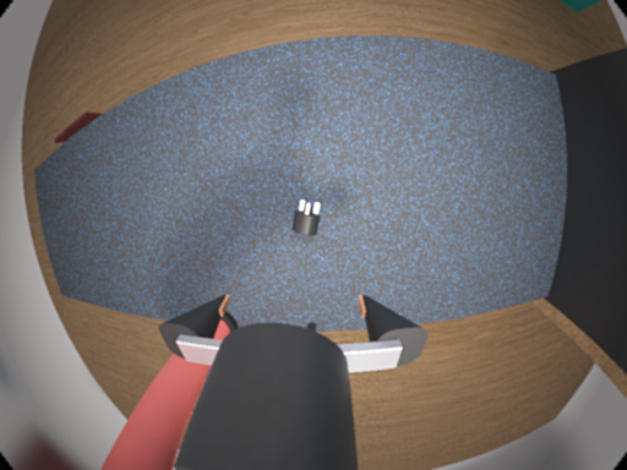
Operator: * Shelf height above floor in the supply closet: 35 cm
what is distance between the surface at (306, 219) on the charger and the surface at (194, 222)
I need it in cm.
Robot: ~21cm.
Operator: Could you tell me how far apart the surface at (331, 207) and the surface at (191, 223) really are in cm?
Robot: ~24.7cm.
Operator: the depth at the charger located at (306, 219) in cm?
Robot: ~33cm.
